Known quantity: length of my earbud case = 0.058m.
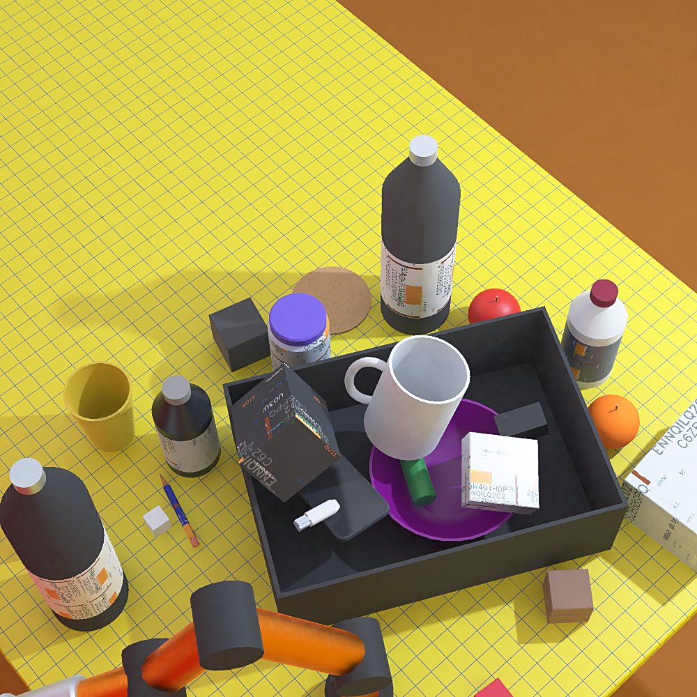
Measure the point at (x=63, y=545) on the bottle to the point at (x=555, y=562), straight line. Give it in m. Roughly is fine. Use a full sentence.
Measured point to point, the point at (x=63, y=545) on the bottle and the point at (x=555, y=562) are 0.6m apart.
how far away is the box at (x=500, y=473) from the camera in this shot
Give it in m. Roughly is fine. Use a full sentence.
The distance from the camera to the box at (x=500, y=473) is 1.4m.
